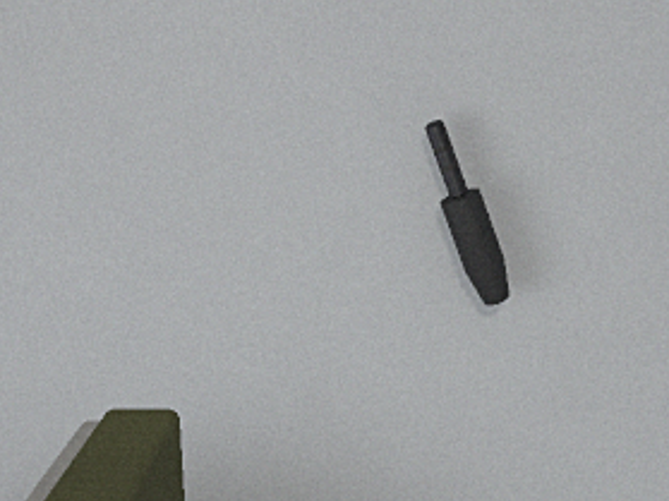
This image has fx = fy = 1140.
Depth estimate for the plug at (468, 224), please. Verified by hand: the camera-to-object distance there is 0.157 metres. 0.157 metres
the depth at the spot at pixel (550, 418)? 0.17 metres
